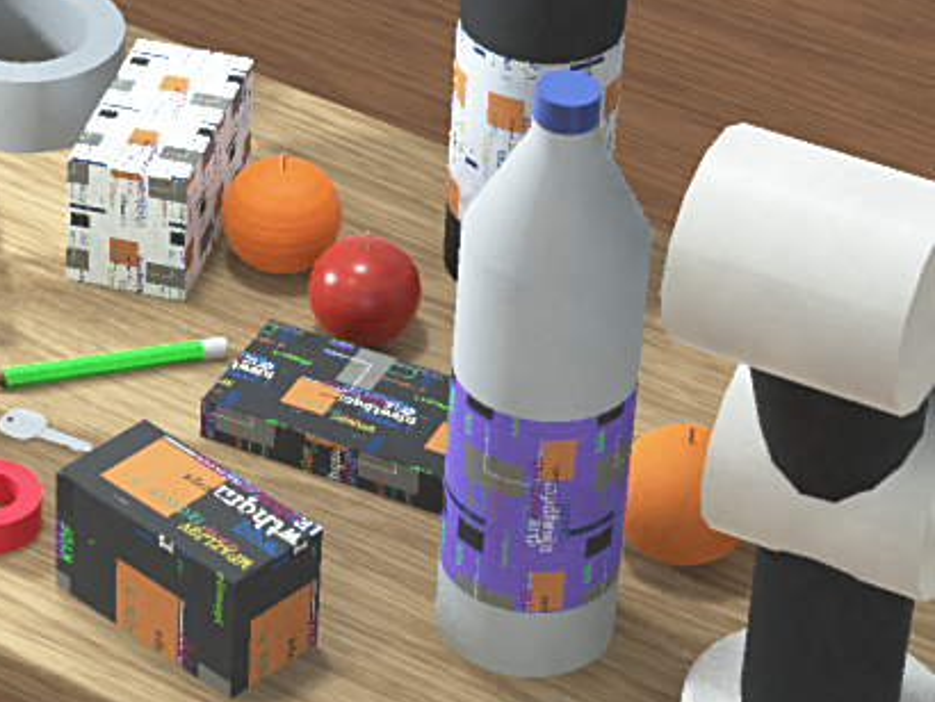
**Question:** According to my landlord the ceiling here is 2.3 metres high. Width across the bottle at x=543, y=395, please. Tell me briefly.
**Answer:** 0.09 metres or so.

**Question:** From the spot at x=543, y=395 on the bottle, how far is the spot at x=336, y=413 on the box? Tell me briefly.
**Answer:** Around 0.24 metres, point to point.

